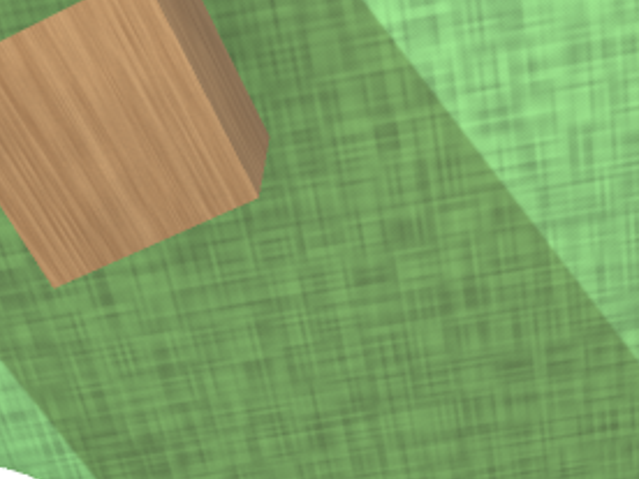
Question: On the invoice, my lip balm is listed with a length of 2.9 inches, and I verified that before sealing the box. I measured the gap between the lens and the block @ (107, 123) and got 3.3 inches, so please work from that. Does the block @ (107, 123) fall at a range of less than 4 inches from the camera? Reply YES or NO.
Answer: YES.

